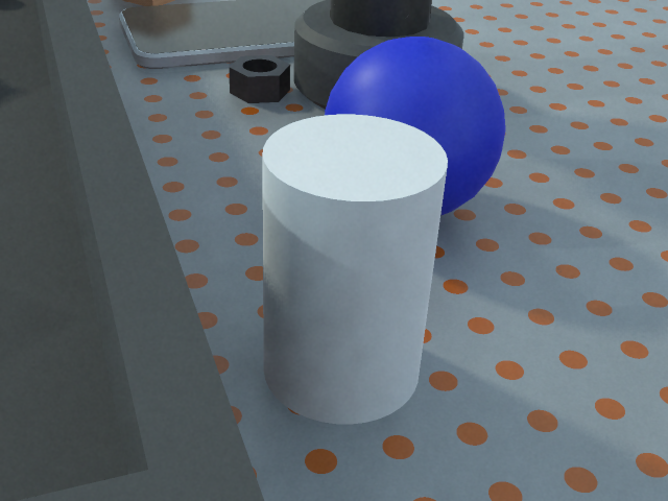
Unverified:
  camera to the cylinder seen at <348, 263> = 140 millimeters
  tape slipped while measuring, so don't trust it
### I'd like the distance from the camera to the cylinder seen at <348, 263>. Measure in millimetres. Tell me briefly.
197 millimeters from the camera.

